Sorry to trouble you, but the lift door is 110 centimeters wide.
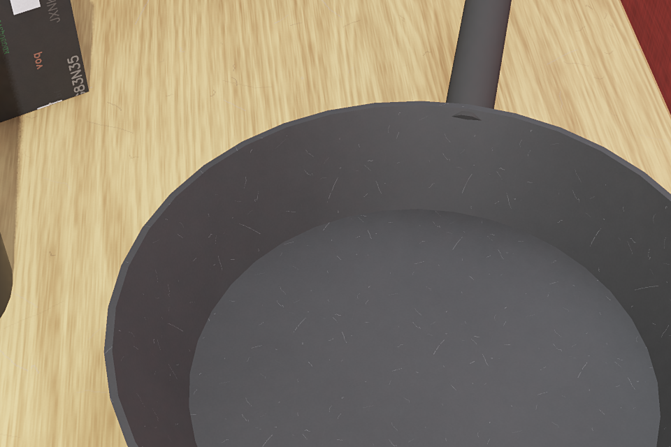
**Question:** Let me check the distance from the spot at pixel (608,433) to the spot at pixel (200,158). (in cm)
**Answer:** 23

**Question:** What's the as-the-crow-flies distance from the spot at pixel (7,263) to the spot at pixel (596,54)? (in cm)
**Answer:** 31.6

